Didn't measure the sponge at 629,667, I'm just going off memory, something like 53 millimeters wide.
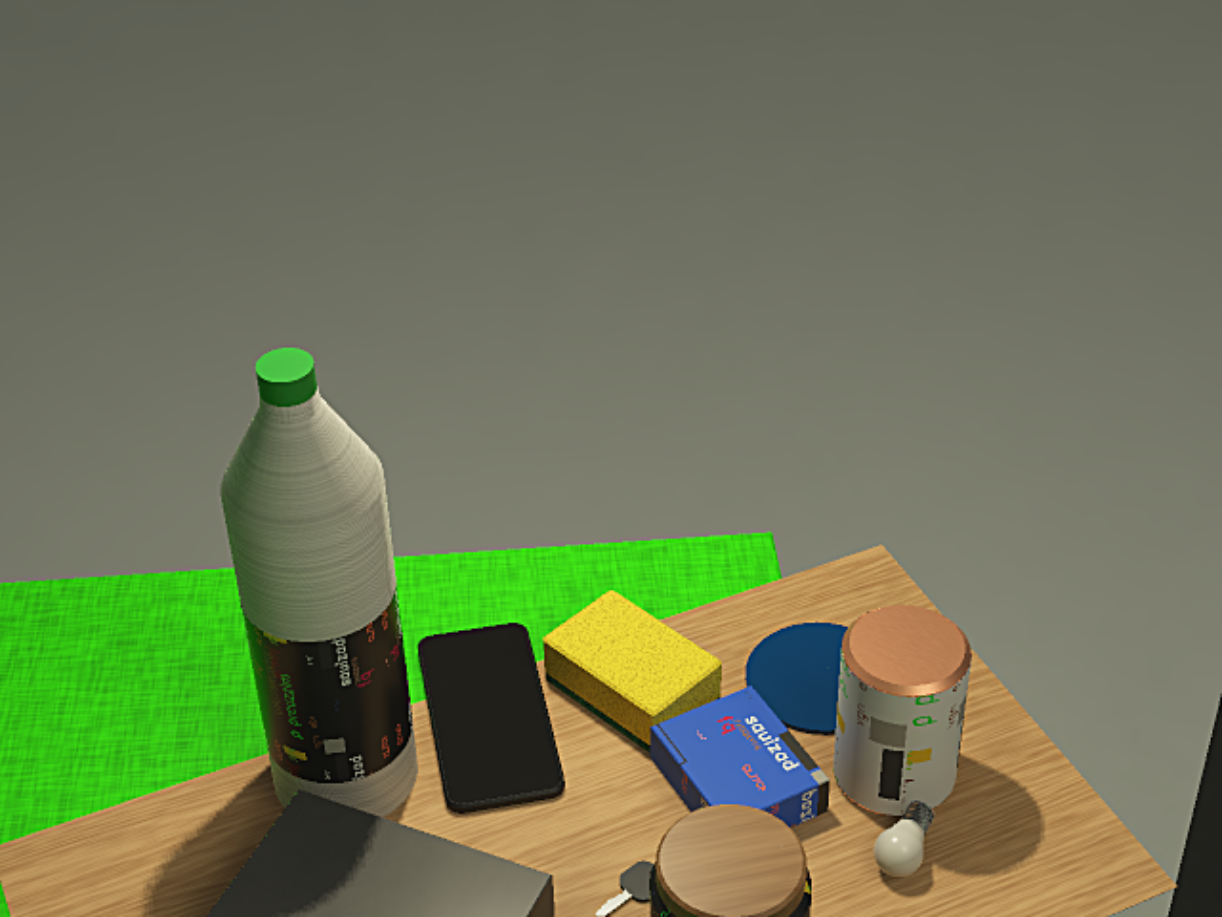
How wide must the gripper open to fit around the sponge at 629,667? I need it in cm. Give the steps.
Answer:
Distance from the camera ≈ 127.8 cm
Endpoints: (598, 715), (662, 624)
Size in pixels = √((662 - 598)² + (715 - 624)²) = 111 px
Focal length ≈ 2040 px
True size = distance from the camera × size in pixels / focal length = 127.8 × 111 / 2040 = 7.0 cm
